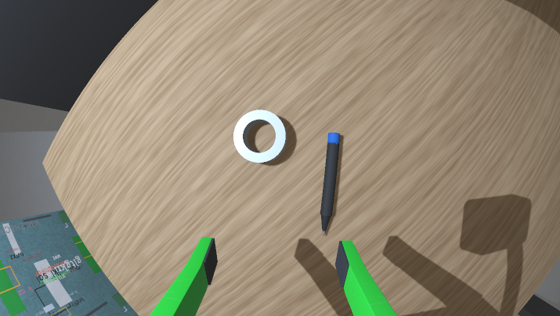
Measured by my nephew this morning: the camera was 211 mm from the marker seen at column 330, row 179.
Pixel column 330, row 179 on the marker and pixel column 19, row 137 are 1948 mm apart.
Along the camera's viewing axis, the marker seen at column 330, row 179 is 211 mm out.
